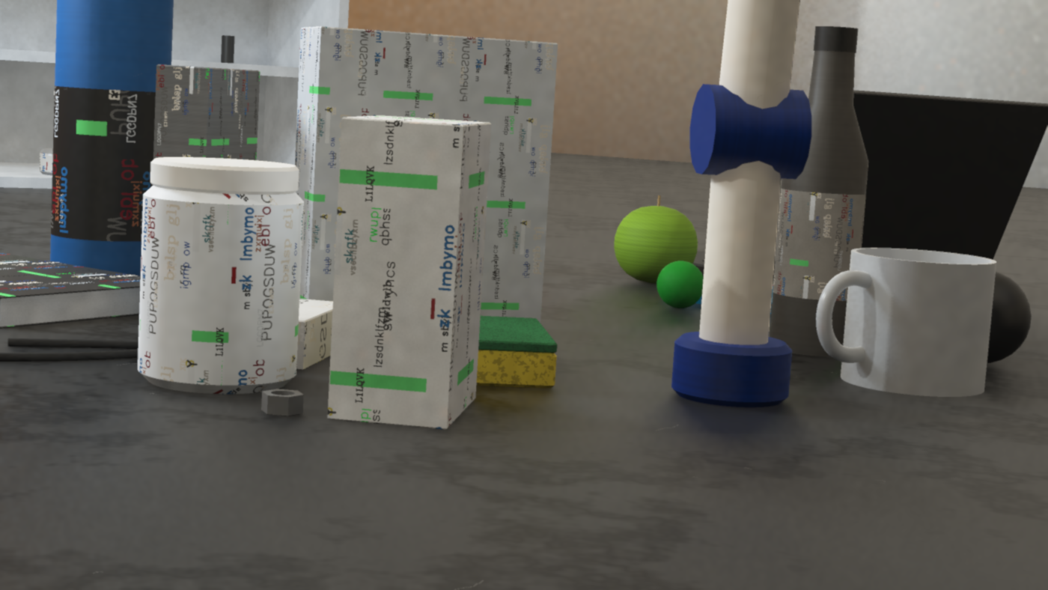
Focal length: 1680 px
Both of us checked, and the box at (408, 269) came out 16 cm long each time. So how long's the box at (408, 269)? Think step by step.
Physical size = 16.0 cm (your figure)
No estimate is needed, so the answer is 16.0 cm.
